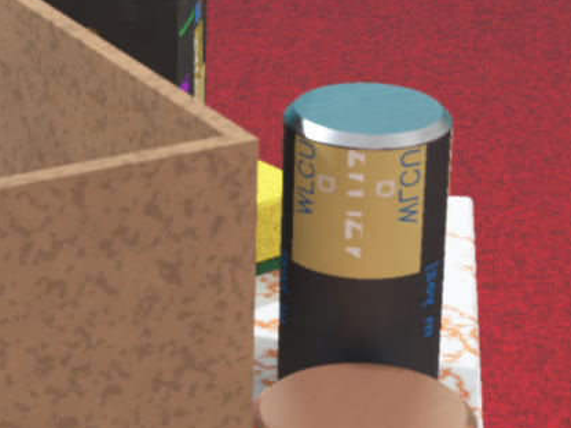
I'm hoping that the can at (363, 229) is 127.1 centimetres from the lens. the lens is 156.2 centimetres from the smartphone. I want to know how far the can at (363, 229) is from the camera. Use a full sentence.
Along the camera's viewing axis, the can at (363, 229) is 89.4 centimetres out.
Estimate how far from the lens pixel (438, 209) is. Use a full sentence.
In camera coordinates, pixel (438, 209) has a depth of 90.7 centimetres.
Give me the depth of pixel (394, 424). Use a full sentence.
Along the camera's viewing axis, pixel (394, 424) is 85.4 centimetres out.
